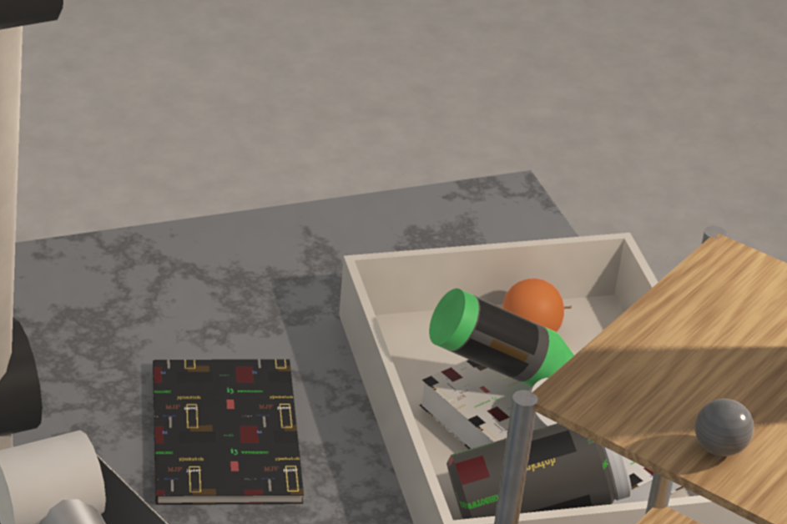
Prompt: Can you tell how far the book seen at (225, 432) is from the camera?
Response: 76.7 inches.

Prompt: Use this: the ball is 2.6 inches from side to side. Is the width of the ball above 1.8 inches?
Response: Yes.

